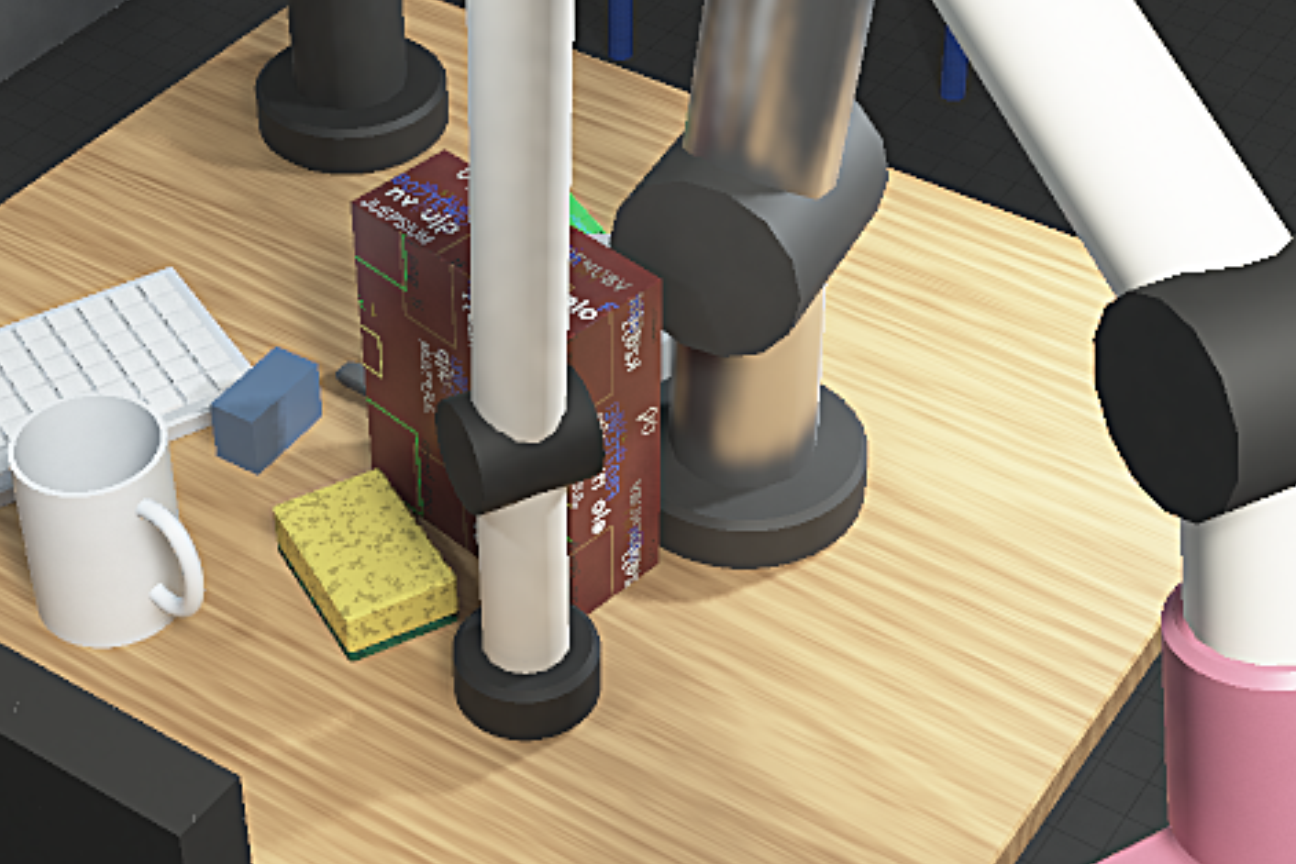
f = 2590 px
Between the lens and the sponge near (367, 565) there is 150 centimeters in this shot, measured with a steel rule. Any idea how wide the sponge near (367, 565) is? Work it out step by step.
Distance = 150.0 cm, as given
Endpoints: (311, 598), (420, 528)
Size in pixels = sqrt((420 - 311)^2 + (598 - 528)^2) = 130 px
Real size = distance * size in pixels / focal length = 150.0 * 130 / 2590 = 7.5 cm
